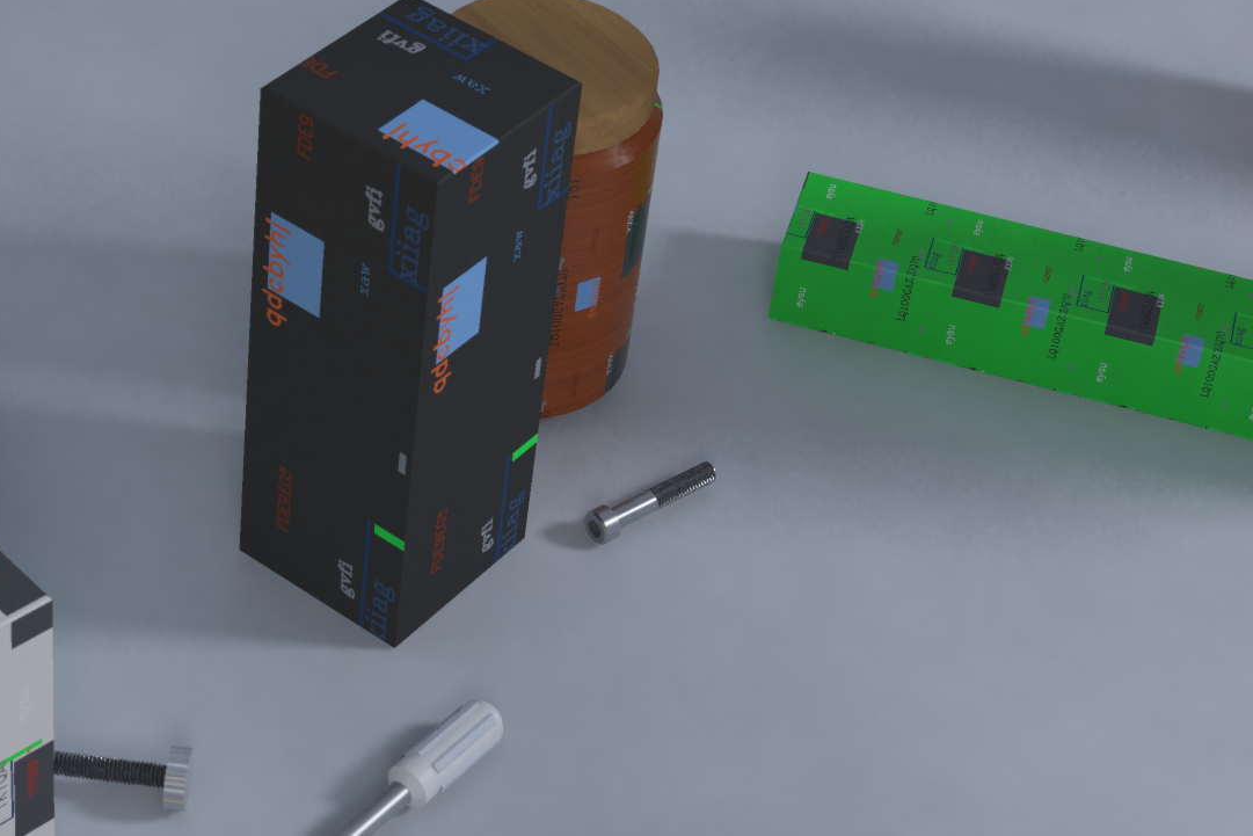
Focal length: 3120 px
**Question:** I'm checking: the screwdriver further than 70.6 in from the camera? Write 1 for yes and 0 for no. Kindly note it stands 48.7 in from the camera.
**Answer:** 0

